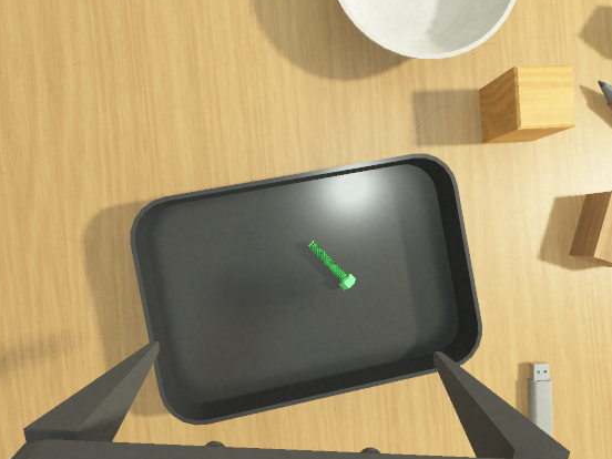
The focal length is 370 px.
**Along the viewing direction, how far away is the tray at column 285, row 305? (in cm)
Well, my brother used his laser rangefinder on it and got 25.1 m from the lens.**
I think there's been a mix-up: it looks like 25.1 centimeters, not 25.1 m.

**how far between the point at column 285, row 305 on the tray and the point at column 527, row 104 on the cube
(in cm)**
approx. 20.1 centimeters

